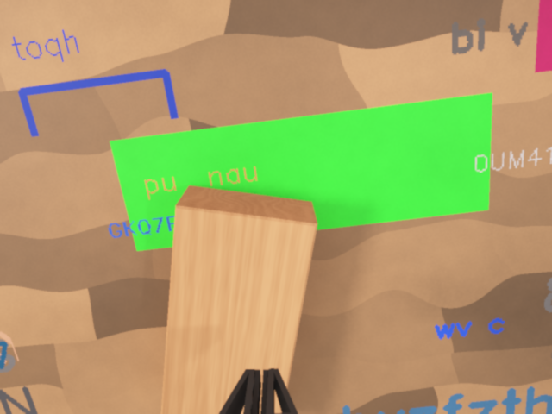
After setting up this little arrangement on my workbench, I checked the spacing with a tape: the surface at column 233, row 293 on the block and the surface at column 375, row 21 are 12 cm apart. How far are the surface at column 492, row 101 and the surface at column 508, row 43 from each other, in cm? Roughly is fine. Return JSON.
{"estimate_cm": 2}
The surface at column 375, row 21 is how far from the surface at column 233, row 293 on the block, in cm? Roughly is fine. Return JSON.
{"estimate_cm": 12}
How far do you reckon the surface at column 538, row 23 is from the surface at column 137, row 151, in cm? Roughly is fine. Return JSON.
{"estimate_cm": 17}
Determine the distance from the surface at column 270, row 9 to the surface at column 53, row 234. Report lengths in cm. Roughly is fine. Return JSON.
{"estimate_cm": 13}
